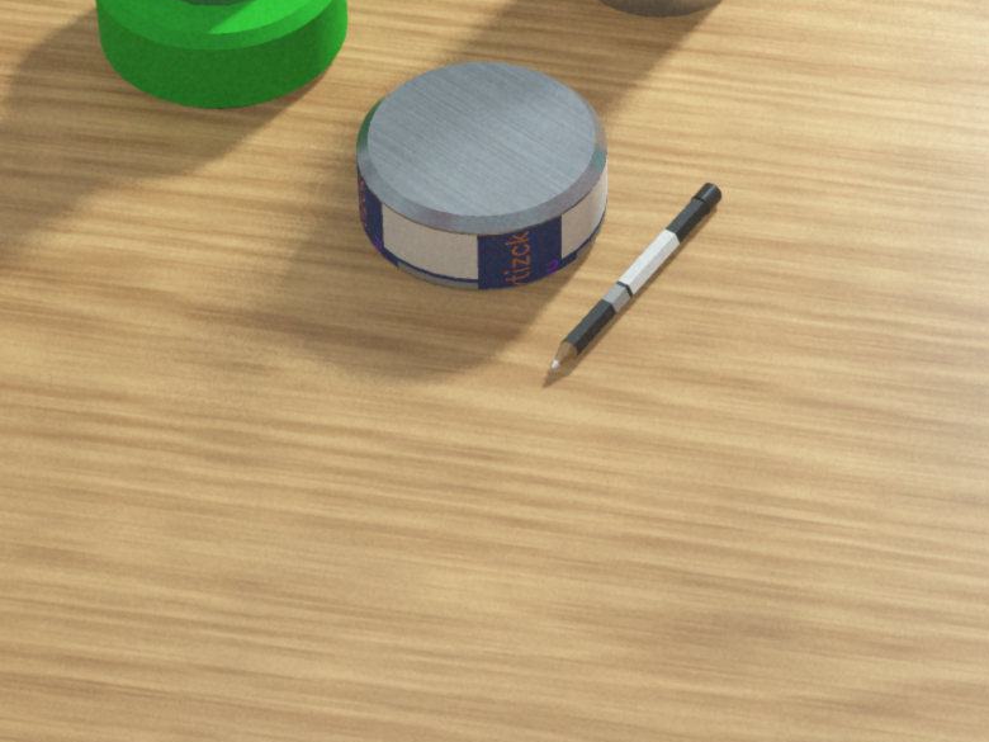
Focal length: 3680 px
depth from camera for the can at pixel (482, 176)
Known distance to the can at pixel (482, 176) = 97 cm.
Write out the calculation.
Depth = 97.0 cm (your figure)
So the depth is 97.0 cm.
